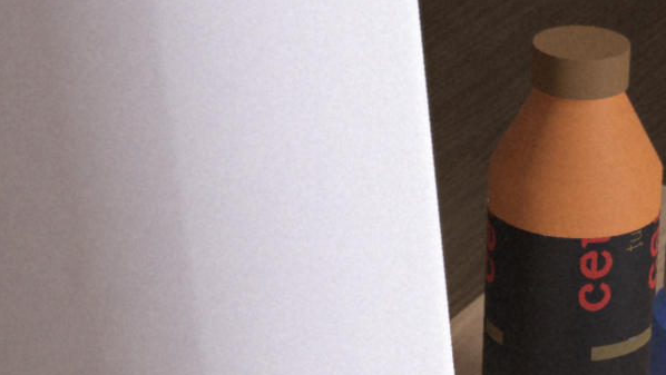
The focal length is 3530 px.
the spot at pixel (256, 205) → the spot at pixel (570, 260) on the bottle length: 67.3cm
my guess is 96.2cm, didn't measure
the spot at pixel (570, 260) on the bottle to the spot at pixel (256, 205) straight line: 67.3cm
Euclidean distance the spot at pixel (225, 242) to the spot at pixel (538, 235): 67.2cm
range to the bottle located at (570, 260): 108.1cm
